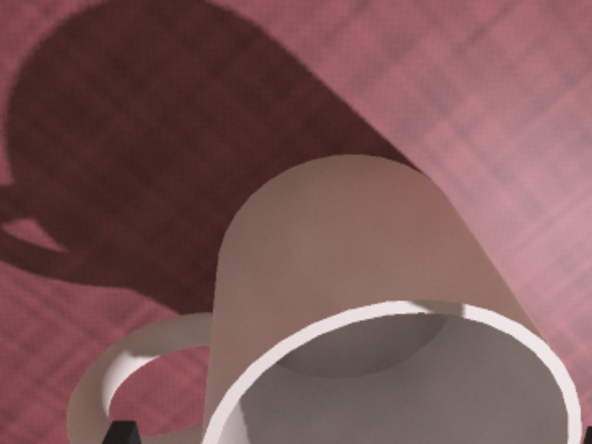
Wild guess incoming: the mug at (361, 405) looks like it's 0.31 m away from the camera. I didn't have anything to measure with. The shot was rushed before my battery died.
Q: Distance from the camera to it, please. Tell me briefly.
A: About 0.227 m.
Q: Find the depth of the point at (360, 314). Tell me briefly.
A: Roughly 0.132 m from the viewpoint.
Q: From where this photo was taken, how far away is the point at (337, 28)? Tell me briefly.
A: Approximately 0.193 m.
